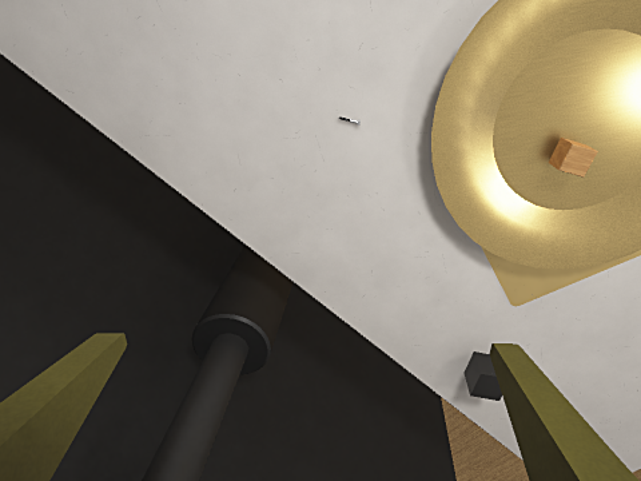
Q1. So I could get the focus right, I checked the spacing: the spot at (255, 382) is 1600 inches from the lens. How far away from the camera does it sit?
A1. 1600 inches can't be right. It looks like about 23.4 inches.

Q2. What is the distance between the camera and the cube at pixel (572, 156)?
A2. approx. 12.6 inches

